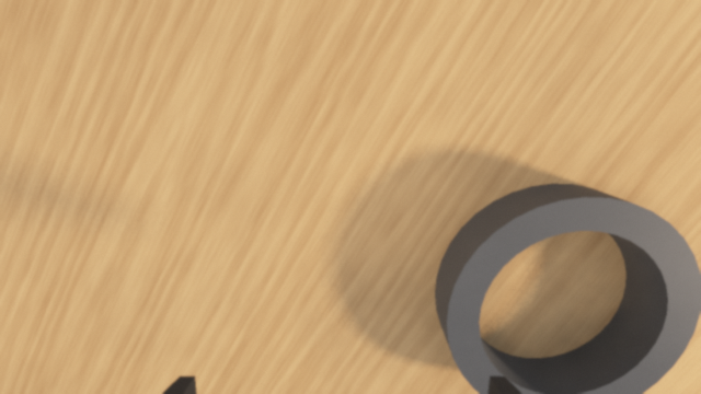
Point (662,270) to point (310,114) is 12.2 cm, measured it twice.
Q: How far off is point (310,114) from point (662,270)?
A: It comes to 12.2 cm.
